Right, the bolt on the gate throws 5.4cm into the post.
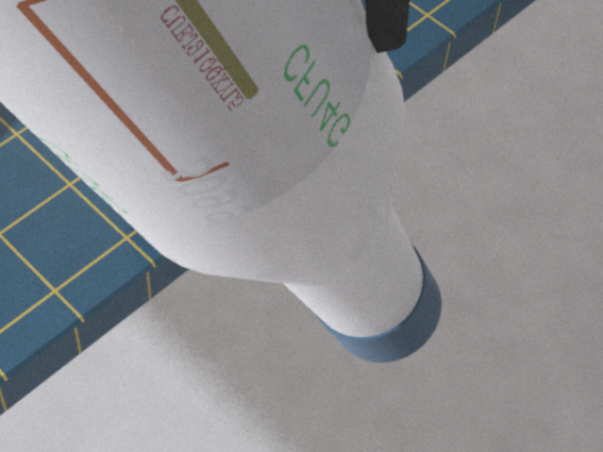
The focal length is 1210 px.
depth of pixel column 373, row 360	31.2cm.
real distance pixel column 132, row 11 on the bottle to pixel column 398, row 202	136.9cm.
